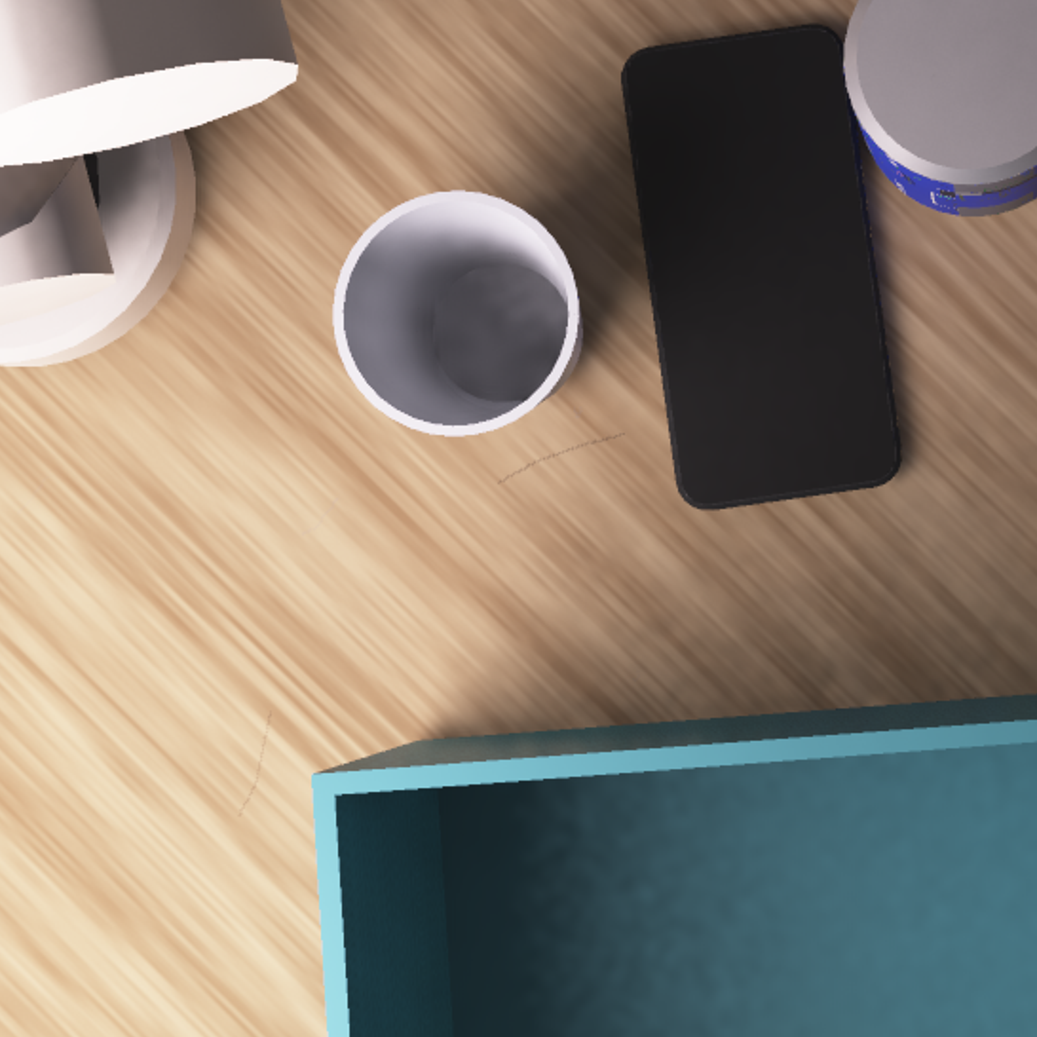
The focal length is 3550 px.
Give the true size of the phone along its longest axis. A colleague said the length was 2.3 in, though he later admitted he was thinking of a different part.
5.9 in
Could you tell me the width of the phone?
2.8 in
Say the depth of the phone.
44.8 in
